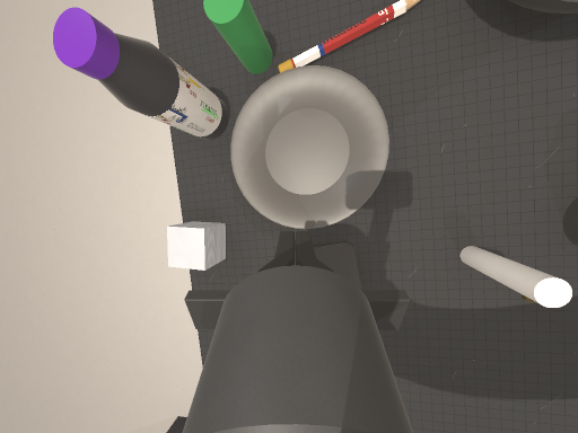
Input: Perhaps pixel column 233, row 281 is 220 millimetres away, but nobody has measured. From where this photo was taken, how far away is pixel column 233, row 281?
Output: Around 260 millimetres.
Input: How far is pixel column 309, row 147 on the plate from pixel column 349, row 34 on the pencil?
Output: Approximately 102 millimetres.
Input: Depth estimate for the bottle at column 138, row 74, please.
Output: Its depth is about 142 millimetres.
